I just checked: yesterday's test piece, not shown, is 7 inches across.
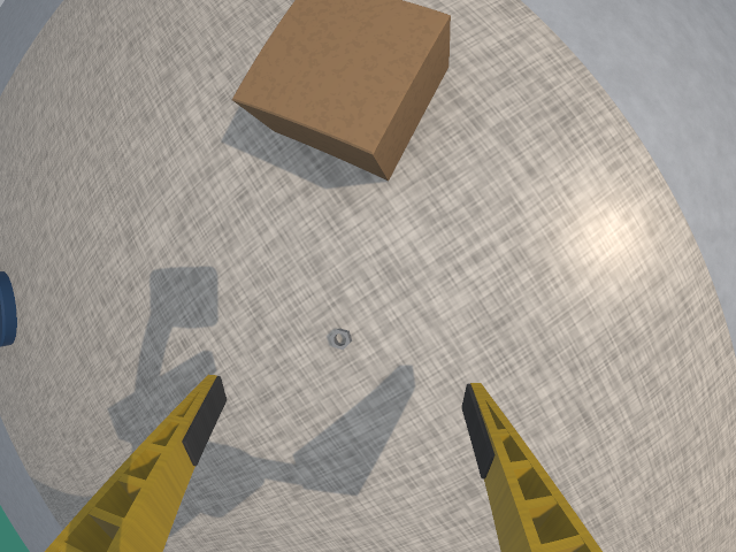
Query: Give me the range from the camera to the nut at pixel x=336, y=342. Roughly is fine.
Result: around 7 inches
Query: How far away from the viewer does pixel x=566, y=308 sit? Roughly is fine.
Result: around 6 inches
